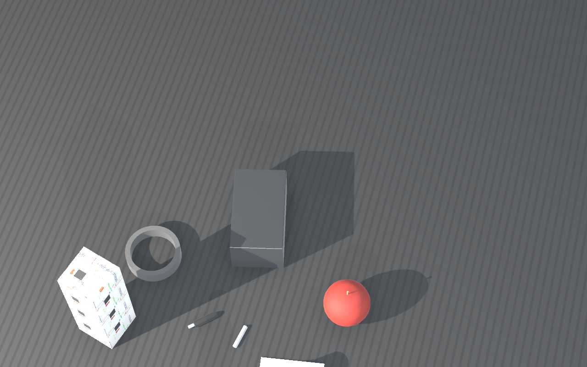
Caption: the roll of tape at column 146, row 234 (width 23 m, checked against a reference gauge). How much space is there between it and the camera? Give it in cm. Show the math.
23 m can't be right, so I'll go by the picture.
Actual size ≈ 9.2 cm
Edges: (126, 259), (180, 247)
Size in the image = √((180 − 126)² + (259 − 247)²) = 55 px
Focal length ≈ 1170 px
Depth = focal length × actual size ÷ size in the image = 1170 × 9.2 ÷ 55 = 195.7 cm
